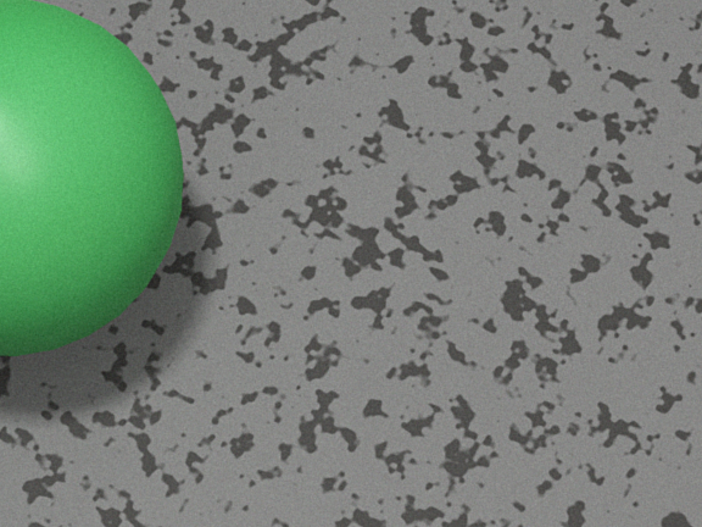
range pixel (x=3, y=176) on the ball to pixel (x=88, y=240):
1.2cm
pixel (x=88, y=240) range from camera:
21.4cm
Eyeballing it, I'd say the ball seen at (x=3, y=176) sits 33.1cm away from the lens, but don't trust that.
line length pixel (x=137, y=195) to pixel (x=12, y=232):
1.5cm
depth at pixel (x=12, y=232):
21.1cm
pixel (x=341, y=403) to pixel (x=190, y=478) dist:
2cm
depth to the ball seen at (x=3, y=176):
20.9cm
